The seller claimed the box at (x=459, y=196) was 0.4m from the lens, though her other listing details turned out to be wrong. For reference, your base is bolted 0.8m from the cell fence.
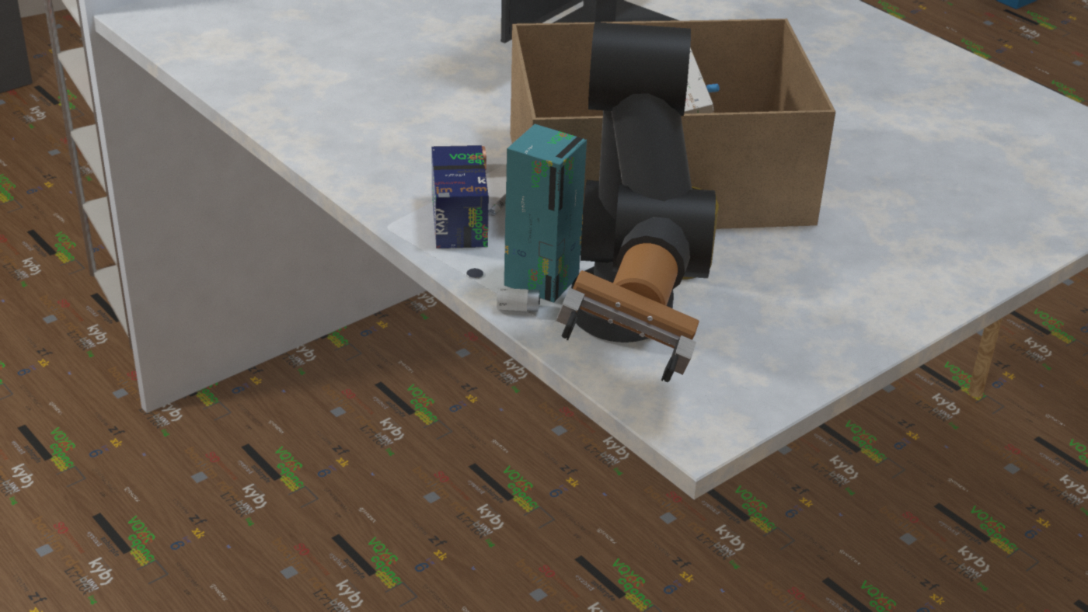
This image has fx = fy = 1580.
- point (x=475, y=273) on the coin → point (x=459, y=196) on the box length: 0.1m
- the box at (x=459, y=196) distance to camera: 2m
